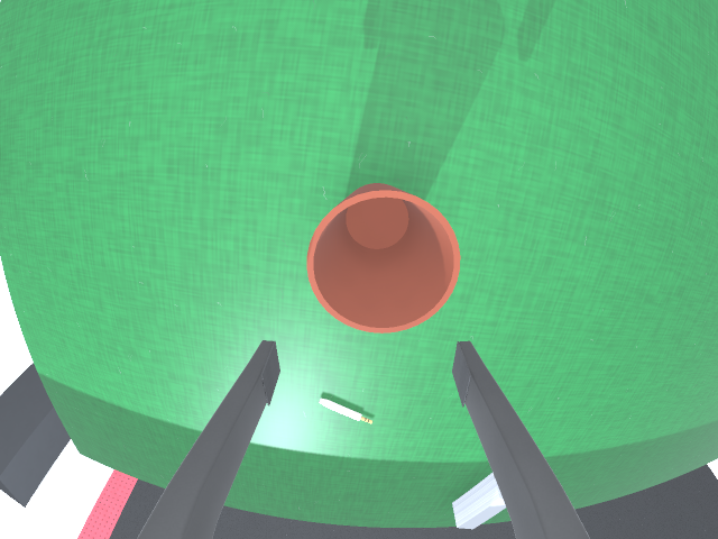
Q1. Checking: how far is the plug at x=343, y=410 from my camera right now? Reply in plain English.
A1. The camera depth at the plug at x=343, y=410 is 29.5 cm.

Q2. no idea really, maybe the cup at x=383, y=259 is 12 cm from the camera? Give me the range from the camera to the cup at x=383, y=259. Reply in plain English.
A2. The cup at x=383, y=259 has a depth from the camera of 22.2 cm.

